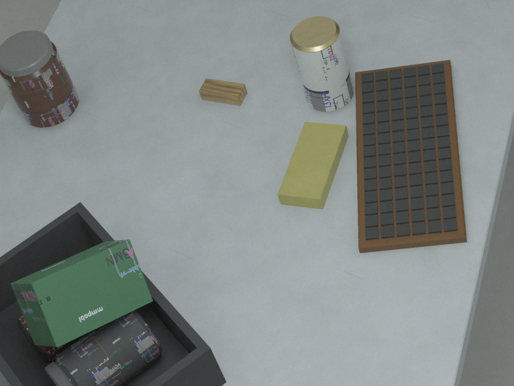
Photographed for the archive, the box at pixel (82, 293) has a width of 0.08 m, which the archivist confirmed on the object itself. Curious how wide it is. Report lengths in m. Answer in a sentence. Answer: No need to estimate: it's 0.08 m.
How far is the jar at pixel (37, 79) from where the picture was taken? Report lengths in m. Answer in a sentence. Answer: The depth is 1.49 m.
